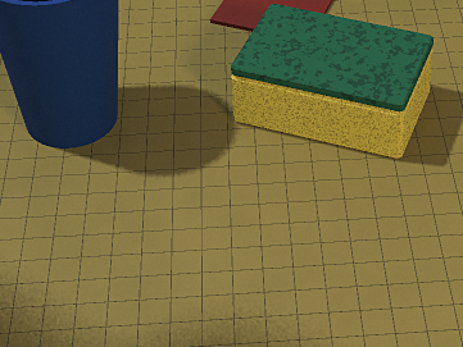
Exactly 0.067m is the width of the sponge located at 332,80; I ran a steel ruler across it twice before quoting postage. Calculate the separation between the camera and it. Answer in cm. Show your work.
Real span = 6.7 cm (from the question)
Edge pixels: (316, 139), (343, 18)
Span in pixels = sqrt((343 - 316)^2 + (139 - 18)^2) = 124 px
Focal length: about 1200 px
Distance from the camera = focal length * real span / span in pixels = 1200 * 6.7 / 124 = 64.8 cm
